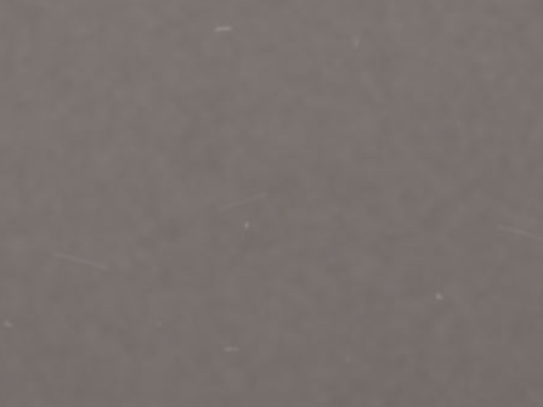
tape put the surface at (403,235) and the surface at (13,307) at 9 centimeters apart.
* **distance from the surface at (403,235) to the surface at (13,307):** 9 centimeters
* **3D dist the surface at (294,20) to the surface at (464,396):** 13 centimeters
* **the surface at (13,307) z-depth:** 55 centimeters
